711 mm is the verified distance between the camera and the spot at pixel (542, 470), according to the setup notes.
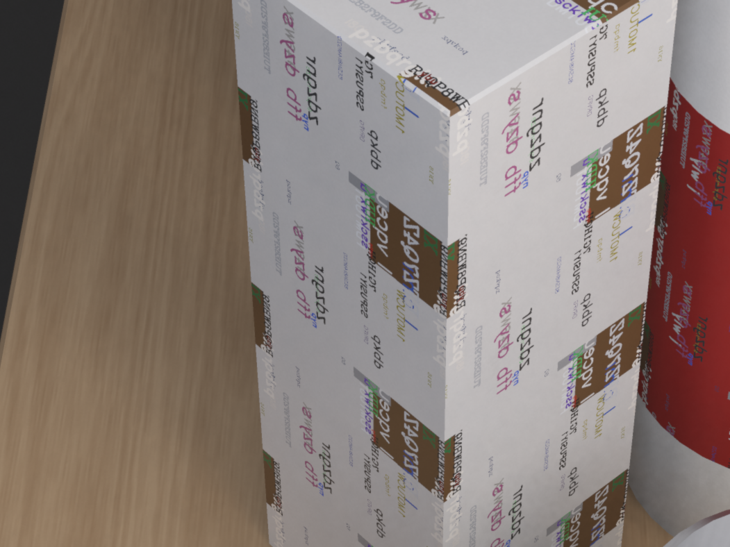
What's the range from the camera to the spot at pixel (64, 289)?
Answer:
approximately 882 mm
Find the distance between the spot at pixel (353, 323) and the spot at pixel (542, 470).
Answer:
approximately 86 mm
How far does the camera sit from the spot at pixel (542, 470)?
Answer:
711 mm
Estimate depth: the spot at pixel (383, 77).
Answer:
approximately 587 mm
